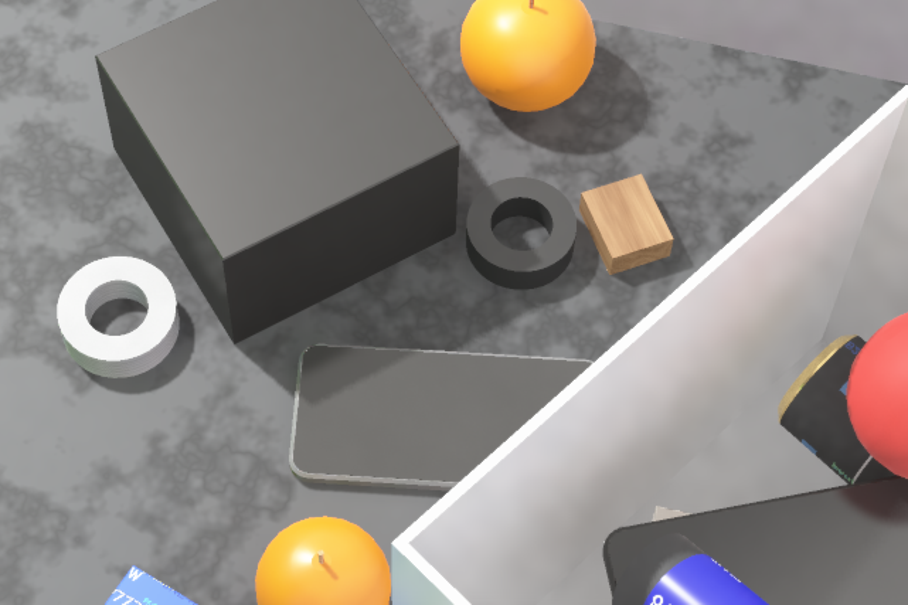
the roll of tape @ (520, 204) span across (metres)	0.056
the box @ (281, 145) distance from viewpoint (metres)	1.071
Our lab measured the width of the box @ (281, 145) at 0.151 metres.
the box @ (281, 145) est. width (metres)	0.151
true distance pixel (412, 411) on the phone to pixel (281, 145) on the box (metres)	0.146
